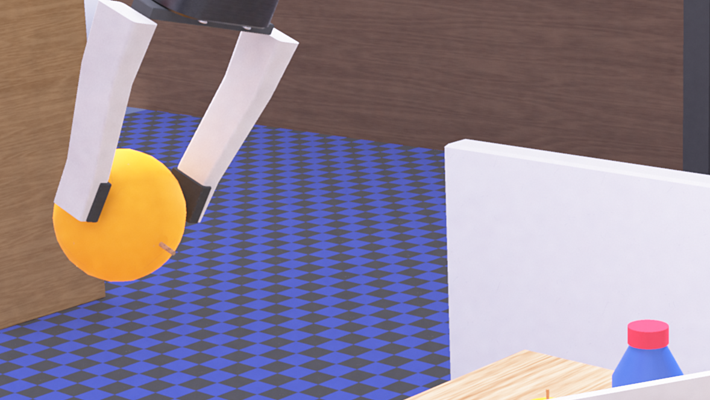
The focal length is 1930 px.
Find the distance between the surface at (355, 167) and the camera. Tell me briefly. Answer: Around 568.2 cm.
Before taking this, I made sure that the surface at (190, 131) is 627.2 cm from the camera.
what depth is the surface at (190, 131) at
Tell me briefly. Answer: 627.2 cm, going by the figure you gave.
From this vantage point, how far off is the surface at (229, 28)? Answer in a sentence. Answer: That's 97.6 cm.
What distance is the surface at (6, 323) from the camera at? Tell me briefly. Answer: 426.3 cm from the camera.
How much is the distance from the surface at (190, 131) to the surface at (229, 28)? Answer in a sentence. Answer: It comes to 531.8 cm.
